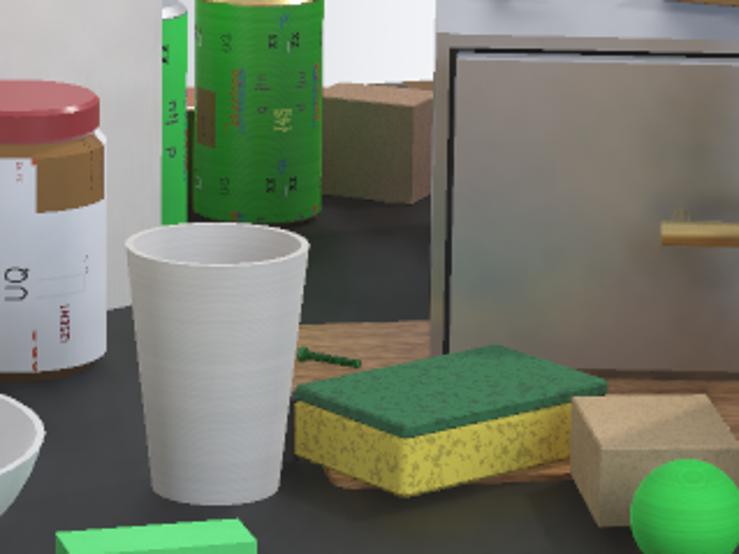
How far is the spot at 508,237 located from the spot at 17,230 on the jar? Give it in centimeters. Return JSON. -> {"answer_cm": 21}
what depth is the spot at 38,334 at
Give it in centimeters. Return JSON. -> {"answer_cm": 161}
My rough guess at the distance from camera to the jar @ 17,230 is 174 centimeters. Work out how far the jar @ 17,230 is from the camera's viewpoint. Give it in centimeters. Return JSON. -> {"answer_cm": 159}
